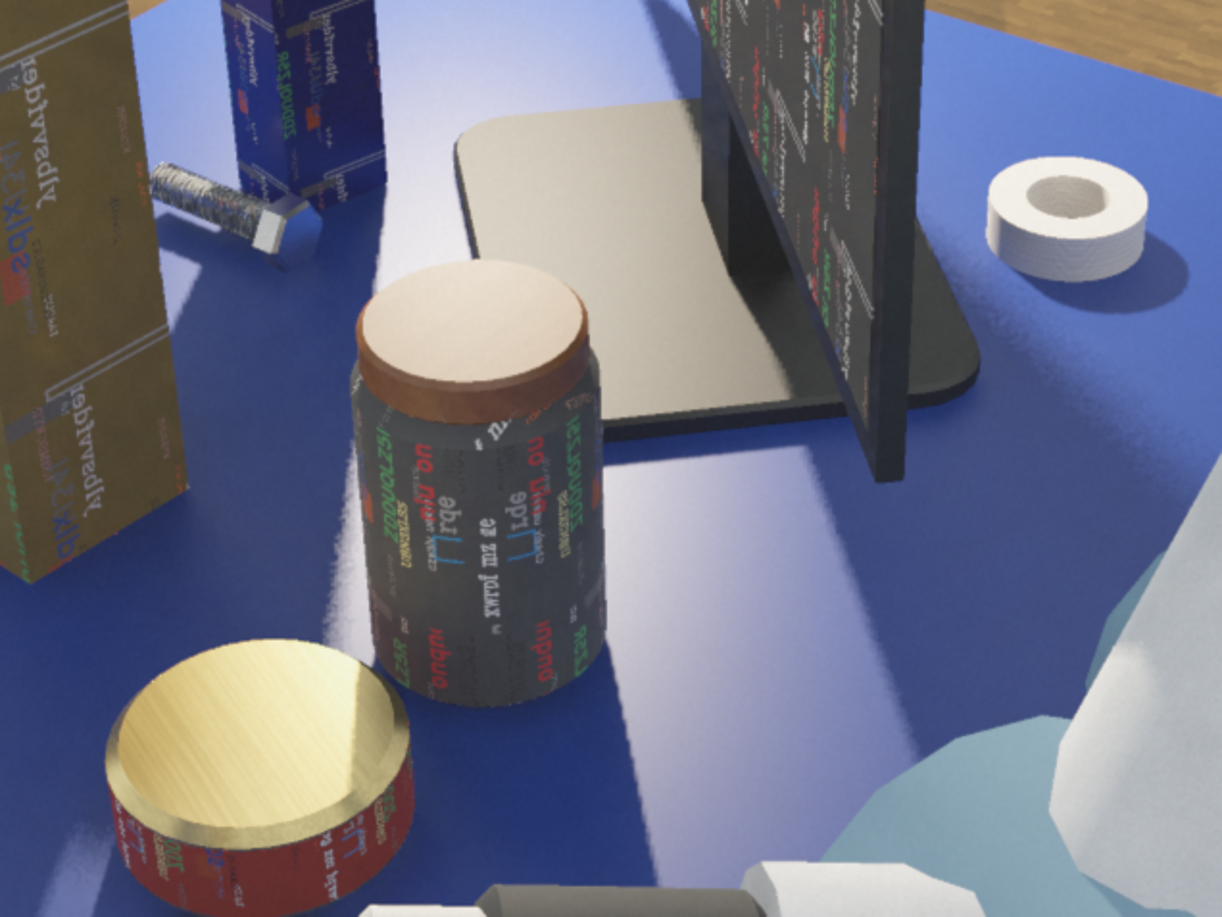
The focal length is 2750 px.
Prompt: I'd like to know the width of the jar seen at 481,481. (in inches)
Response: 2.8 inches.

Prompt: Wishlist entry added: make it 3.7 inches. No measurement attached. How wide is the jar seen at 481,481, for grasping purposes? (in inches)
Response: 2.8 inches.

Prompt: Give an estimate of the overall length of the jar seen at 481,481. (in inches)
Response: 5.2 inches.

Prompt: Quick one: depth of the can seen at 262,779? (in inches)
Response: 29.7 inches.

